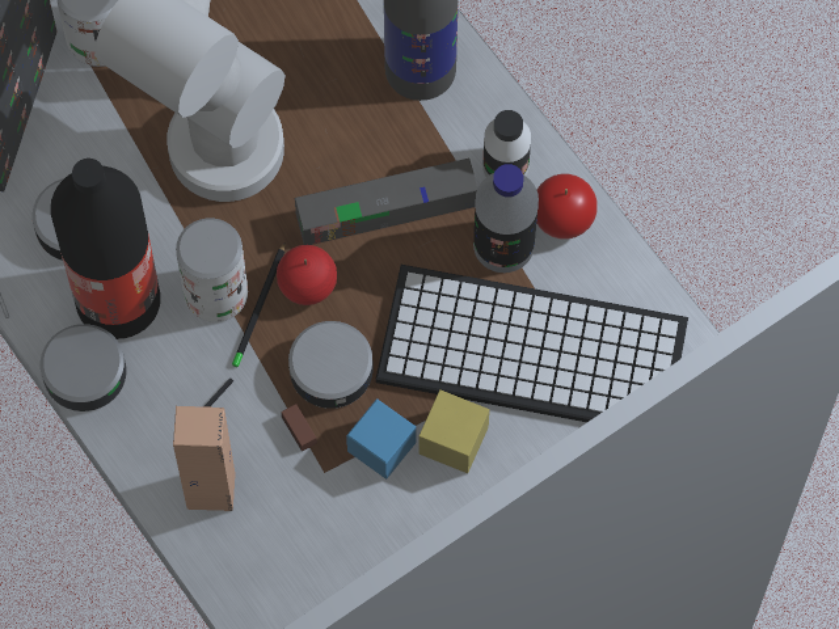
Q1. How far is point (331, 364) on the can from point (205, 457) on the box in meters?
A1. 0.22 m

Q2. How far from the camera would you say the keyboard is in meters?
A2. 3.08 m

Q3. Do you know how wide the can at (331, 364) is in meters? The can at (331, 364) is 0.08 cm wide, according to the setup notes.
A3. Roughly 0.08 m. The 0.08 cm figure must have the wrong number or unit.

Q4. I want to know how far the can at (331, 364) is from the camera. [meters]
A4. 3.05 m

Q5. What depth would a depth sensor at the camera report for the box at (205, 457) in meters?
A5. 2.88 m

